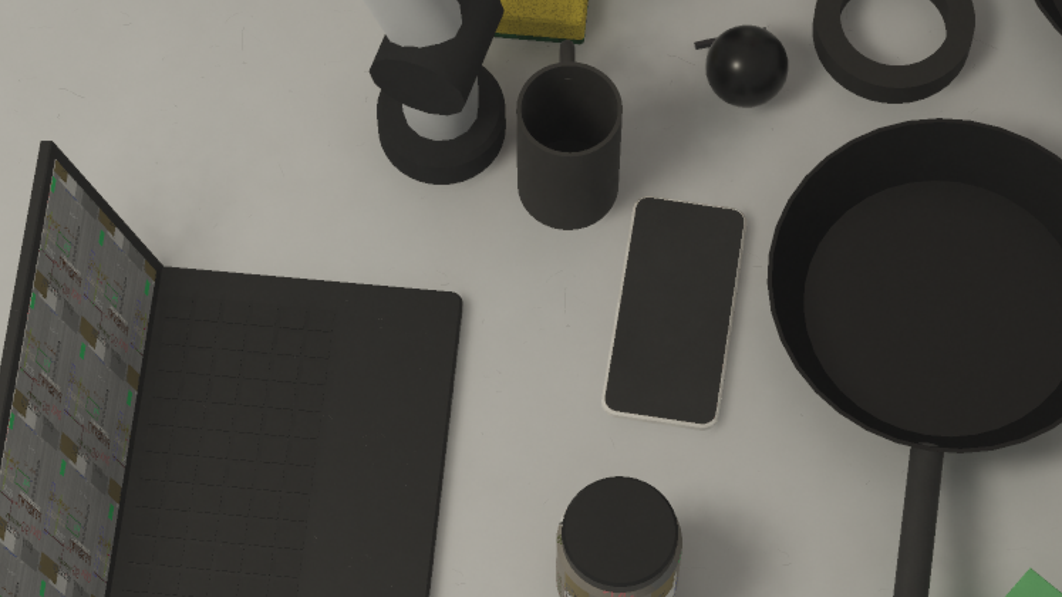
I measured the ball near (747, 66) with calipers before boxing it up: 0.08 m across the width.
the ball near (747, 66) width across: 0.08 m.
